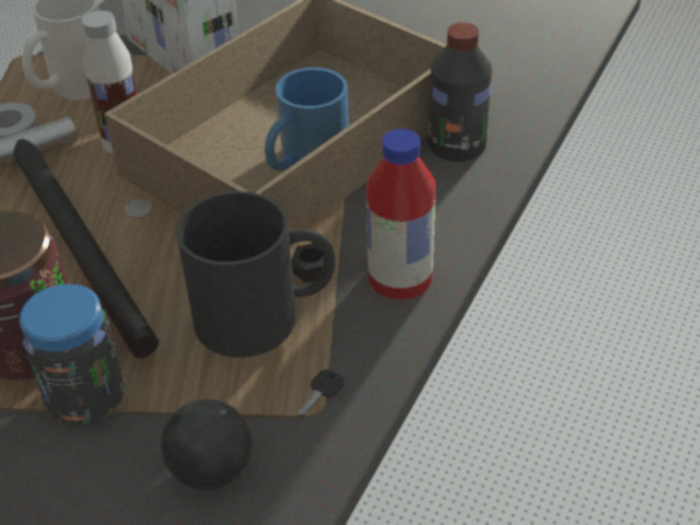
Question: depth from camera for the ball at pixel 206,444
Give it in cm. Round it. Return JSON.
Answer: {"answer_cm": 76}

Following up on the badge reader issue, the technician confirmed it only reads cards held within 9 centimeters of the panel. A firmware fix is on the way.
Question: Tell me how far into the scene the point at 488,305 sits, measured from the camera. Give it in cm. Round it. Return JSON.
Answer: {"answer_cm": 219}

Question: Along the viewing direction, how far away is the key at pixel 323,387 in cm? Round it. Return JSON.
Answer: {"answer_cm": 86}

